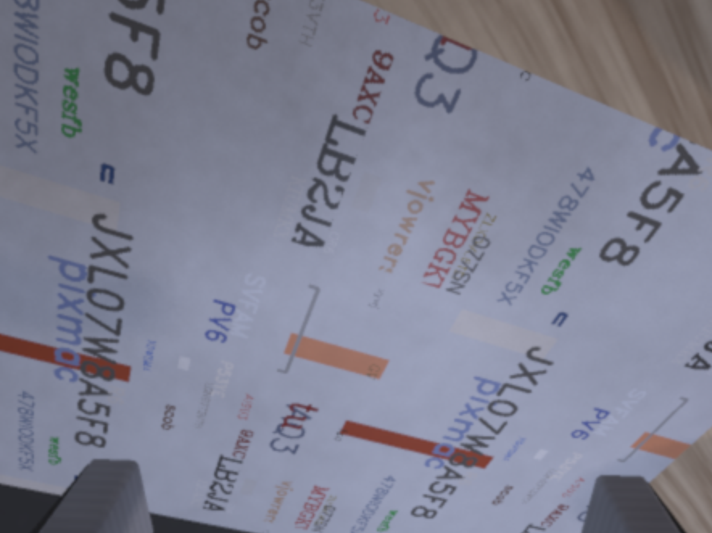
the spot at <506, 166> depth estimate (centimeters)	12.8
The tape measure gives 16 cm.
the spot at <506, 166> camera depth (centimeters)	16
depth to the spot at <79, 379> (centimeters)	21.1
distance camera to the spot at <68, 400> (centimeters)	21.8
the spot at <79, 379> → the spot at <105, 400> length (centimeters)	1.5
